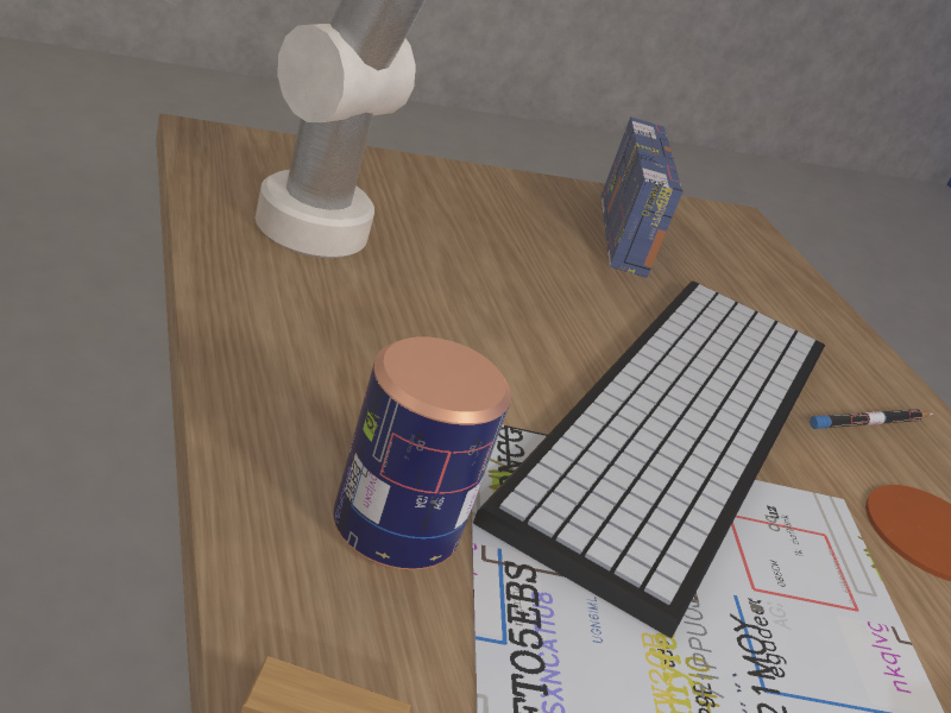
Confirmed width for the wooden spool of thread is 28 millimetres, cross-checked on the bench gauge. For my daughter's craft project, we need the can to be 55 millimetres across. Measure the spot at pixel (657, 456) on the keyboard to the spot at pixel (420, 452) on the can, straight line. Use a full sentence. The distance from the spot at pixel (657, 456) on the keyboard to the spot at pixel (420, 452) on the can is 232 millimetres.
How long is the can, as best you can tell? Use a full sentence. The longest visible dimension of the can is 126 millimetres.
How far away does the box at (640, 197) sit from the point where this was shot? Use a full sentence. The box at (640, 197) has a depth from the camera of 961 millimetres.
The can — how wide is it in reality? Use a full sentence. The true width of the can is 71 millimetres.
